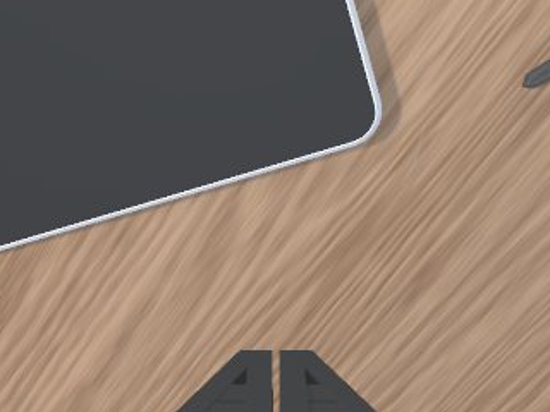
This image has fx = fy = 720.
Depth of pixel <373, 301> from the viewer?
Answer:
approx. 23.3 cm
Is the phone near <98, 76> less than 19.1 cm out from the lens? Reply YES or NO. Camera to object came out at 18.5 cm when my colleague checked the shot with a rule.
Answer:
YES
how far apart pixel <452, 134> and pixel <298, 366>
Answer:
approx. 12.6 cm
